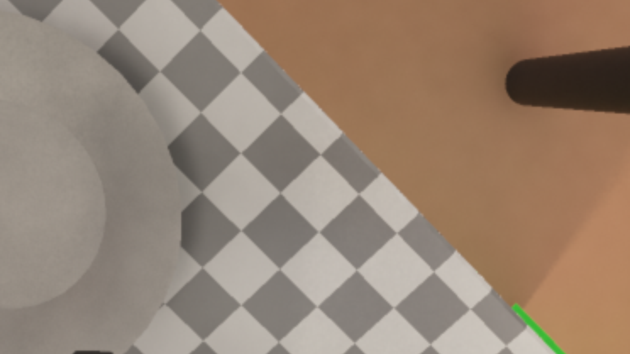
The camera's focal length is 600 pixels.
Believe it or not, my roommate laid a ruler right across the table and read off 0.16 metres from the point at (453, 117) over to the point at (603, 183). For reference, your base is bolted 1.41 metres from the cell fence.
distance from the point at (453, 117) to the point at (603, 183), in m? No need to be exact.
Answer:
0.16 metres.
